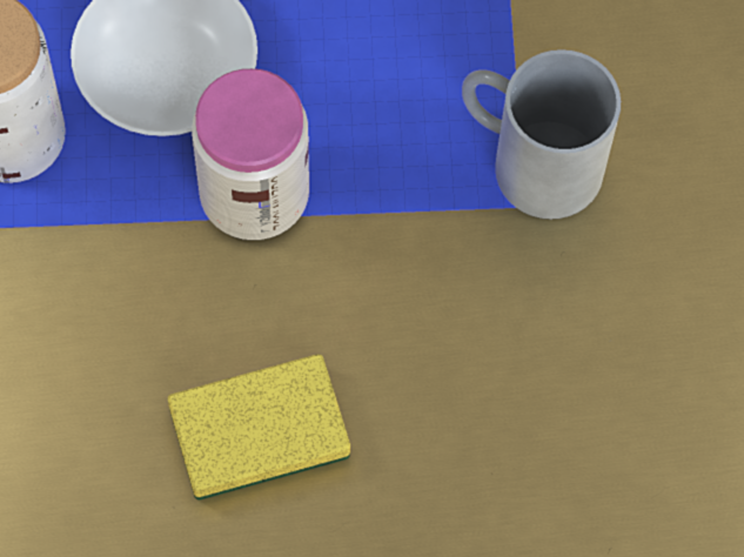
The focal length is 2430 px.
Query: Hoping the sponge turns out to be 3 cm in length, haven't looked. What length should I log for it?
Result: 11 cm.
